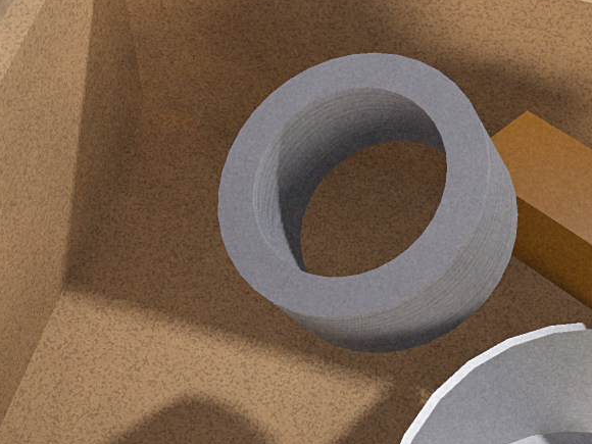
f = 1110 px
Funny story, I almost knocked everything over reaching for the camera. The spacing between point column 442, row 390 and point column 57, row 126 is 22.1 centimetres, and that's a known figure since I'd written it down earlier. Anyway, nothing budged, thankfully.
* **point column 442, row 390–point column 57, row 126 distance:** 22.1 centimetres
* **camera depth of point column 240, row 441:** 53.3 centimetres
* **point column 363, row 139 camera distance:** 46 centimetres
